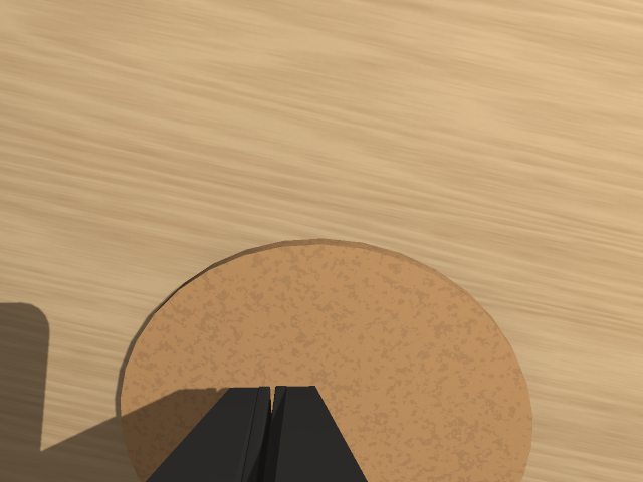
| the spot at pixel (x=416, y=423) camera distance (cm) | 14.1 |
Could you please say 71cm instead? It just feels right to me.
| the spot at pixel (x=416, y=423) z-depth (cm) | 14.1 |
